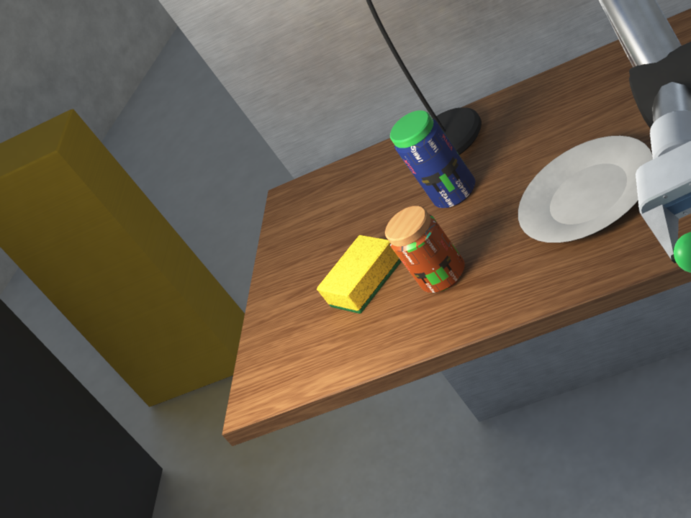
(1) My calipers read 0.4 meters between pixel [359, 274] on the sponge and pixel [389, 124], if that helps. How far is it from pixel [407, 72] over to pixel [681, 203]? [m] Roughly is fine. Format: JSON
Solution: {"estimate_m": 0.5}
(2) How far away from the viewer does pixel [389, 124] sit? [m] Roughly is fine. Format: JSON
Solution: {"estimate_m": 2.1}
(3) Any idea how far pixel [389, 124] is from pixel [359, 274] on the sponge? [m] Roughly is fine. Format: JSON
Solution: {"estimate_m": 0.4}
